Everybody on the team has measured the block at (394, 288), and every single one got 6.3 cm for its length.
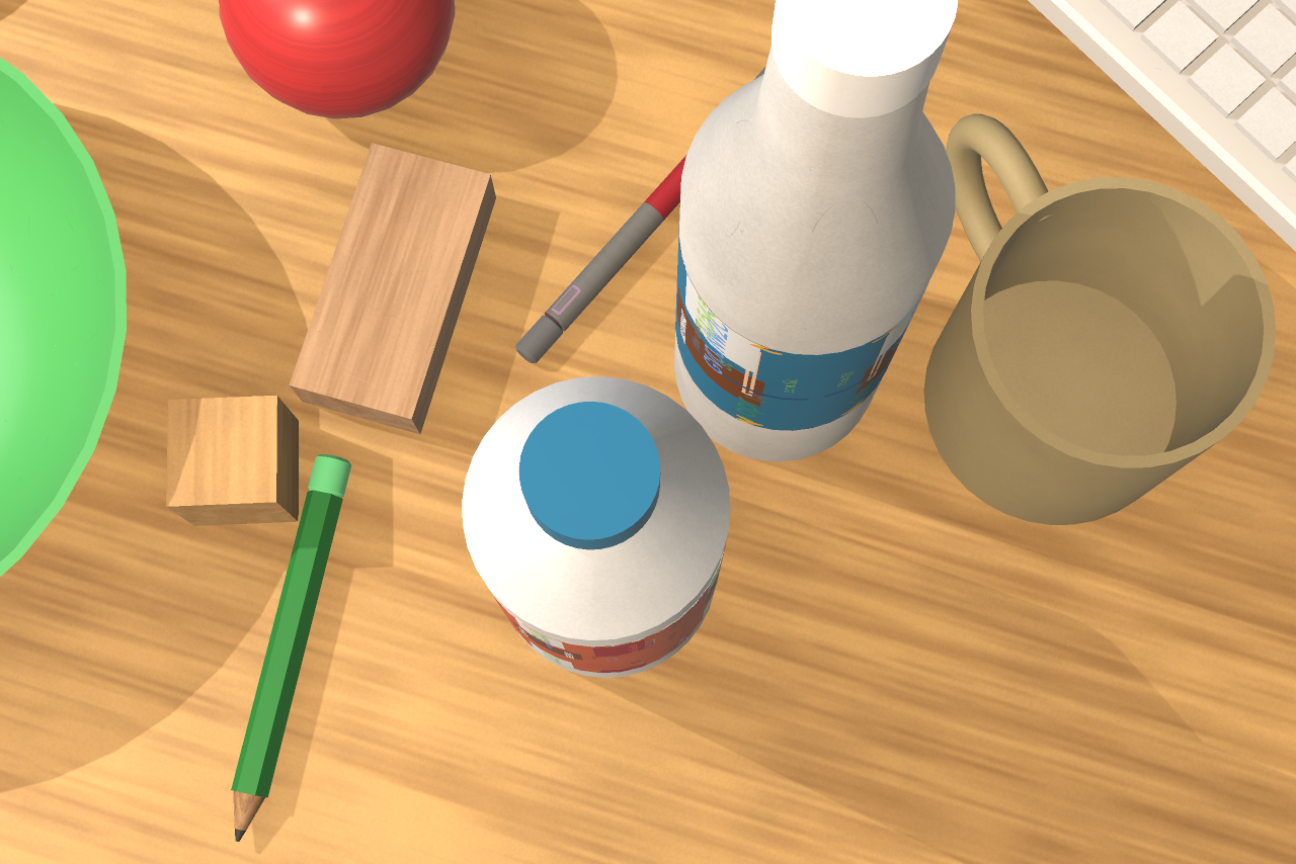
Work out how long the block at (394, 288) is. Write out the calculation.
Real span = 6.3 cm (as stated)
So the length is 6.3 cm.
